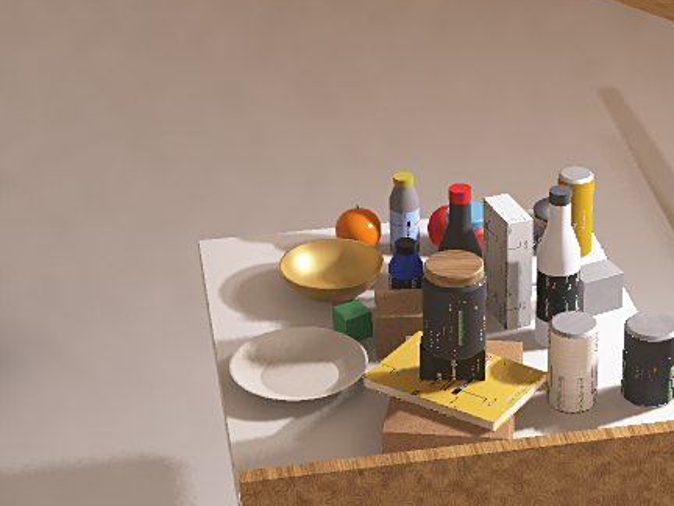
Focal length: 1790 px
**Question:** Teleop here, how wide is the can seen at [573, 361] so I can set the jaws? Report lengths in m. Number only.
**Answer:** 0.06

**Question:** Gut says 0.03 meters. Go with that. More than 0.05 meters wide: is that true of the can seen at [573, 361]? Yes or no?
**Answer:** Yes.

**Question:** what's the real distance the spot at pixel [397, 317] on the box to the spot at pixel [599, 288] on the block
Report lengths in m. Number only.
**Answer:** 0.31

